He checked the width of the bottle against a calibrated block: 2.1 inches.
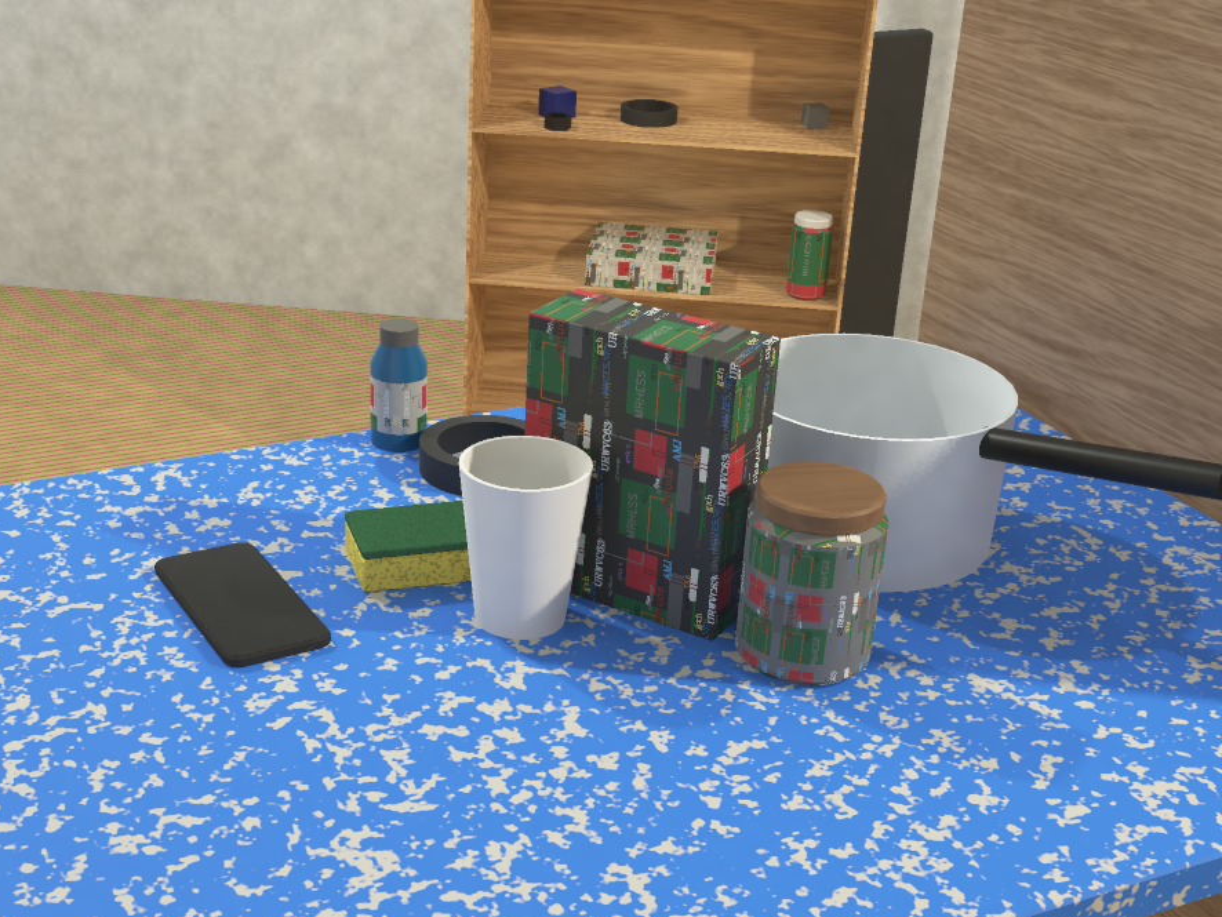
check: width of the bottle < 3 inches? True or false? True
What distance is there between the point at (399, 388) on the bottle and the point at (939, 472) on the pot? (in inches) 21
